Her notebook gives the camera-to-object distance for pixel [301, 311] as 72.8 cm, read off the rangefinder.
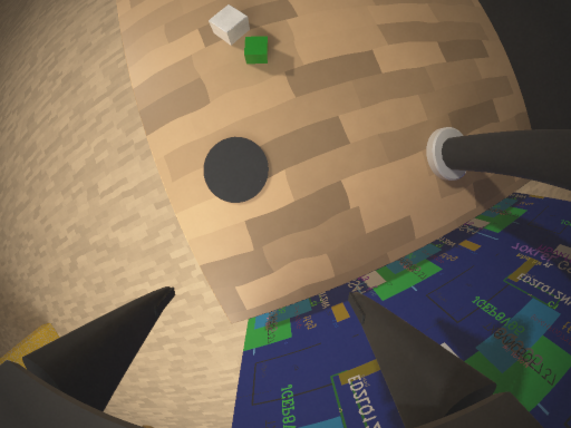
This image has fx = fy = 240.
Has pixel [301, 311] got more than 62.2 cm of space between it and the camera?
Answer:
yes
